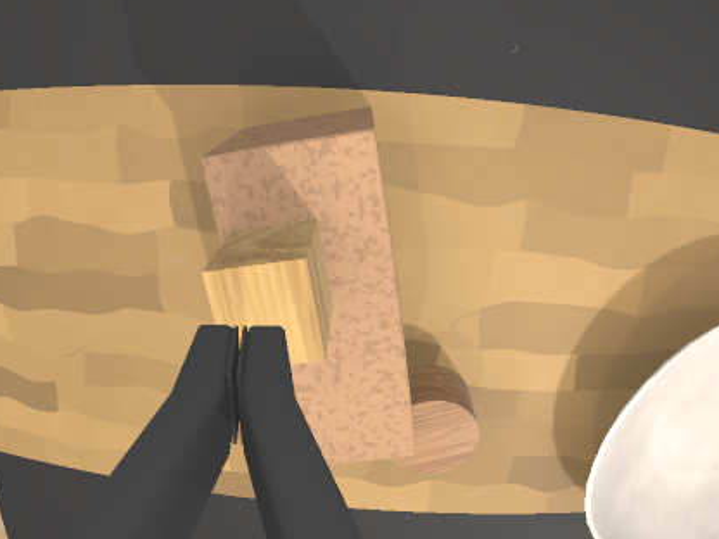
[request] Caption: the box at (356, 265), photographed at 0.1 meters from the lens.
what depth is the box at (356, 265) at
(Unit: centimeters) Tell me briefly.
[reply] That's given as 10 cm.
